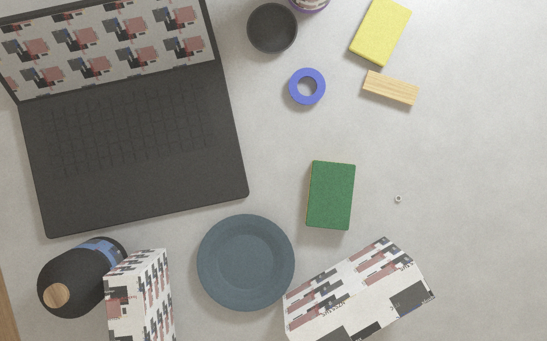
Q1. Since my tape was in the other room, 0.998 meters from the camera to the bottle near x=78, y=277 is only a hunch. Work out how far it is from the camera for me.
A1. ~1.167 meters

